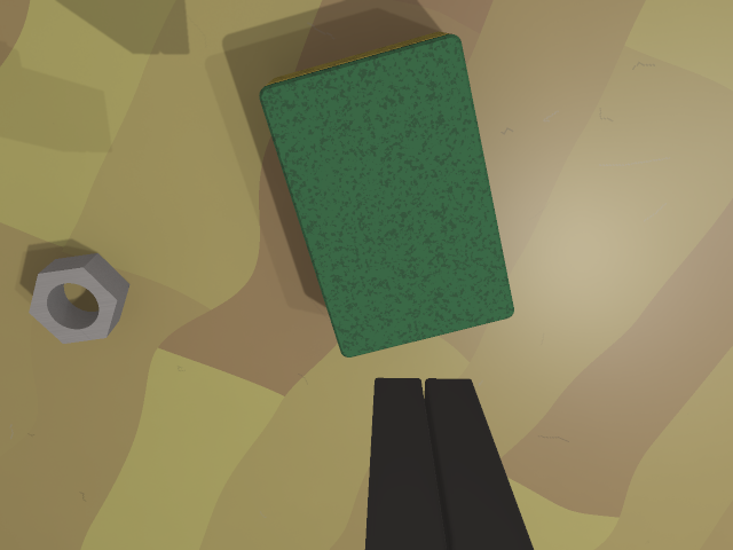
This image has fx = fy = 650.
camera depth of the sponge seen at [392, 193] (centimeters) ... 23.2
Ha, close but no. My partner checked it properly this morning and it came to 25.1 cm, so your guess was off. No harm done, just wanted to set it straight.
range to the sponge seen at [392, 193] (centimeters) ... 25.1
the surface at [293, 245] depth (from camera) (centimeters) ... 29.8
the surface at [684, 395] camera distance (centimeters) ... 33.5
